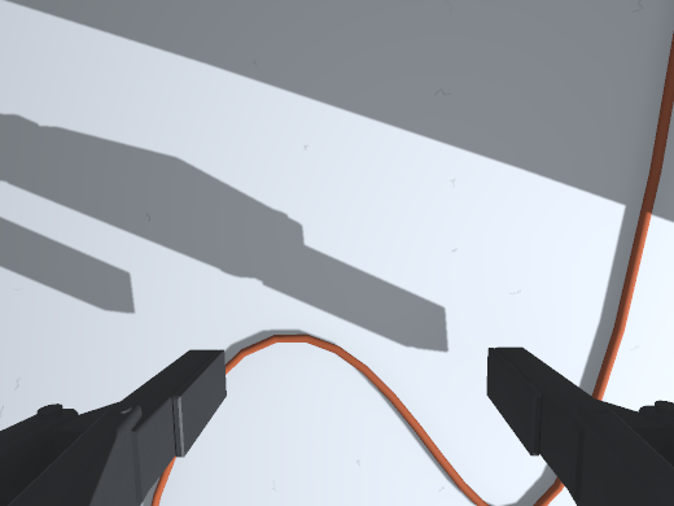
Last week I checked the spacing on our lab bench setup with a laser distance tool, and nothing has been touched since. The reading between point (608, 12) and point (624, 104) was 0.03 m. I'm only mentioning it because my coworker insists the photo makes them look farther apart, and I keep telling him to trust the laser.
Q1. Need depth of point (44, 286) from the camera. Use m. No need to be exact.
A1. ~0.18 m

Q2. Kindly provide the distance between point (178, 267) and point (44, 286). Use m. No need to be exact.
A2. ~0.06 m

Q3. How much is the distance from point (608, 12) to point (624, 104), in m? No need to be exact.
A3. 0.03 m

